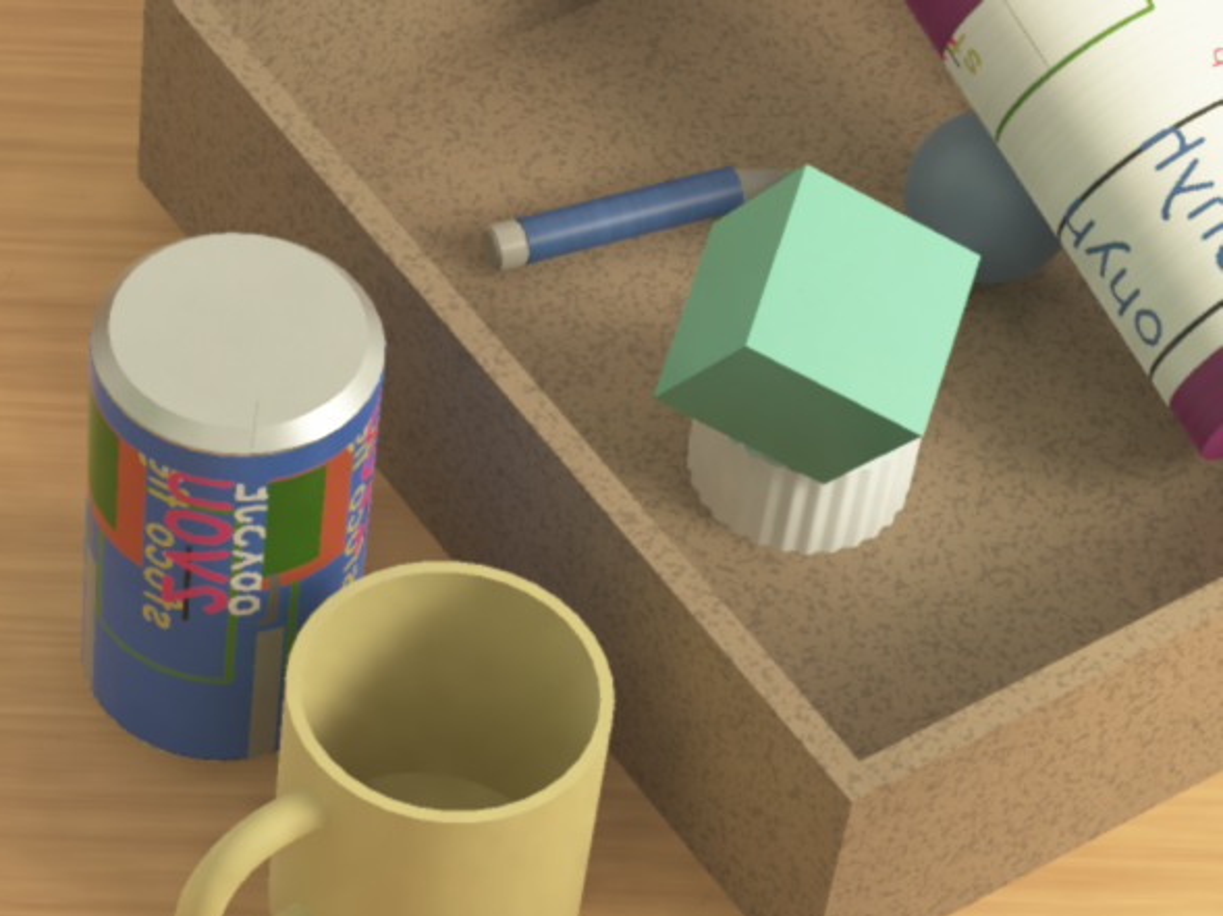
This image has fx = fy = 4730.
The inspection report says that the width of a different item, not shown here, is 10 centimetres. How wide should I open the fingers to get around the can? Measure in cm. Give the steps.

Depth ≈ 107.9 cm
Edges: (85, 493), (367, 502)
Size in the image = sqrt((367 - 85)^2 + (502 - 493)^2) = 282 px
Actual size = depth * size in the image / focal length = 107.9 * 282 / 4730 = 6.4 cm
